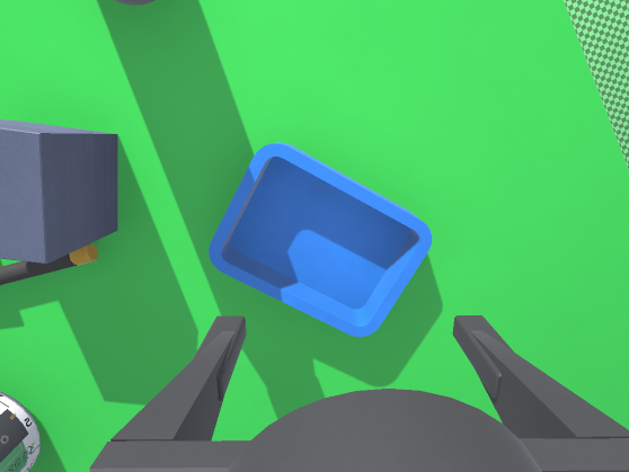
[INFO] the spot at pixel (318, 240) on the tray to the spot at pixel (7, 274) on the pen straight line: 17 centimetres
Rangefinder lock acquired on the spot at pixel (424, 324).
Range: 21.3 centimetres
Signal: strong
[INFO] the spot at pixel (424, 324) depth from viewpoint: 21.3 centimetres
